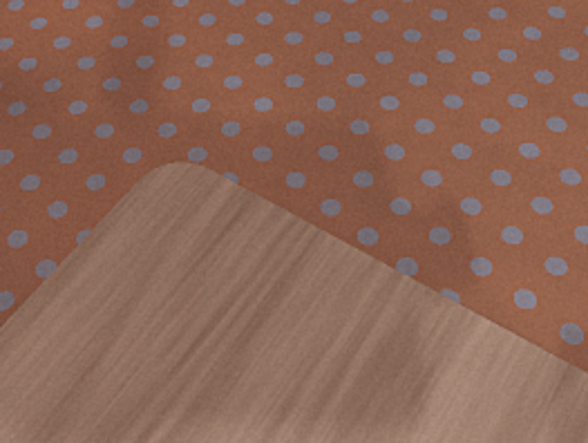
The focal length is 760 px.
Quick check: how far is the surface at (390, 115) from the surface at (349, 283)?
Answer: 6.2 centimeters
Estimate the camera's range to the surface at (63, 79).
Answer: 24.7 centimeters
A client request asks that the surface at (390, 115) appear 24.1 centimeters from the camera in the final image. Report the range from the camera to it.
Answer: 23.8 centimeters
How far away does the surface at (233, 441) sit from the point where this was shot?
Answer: 18 centimeters
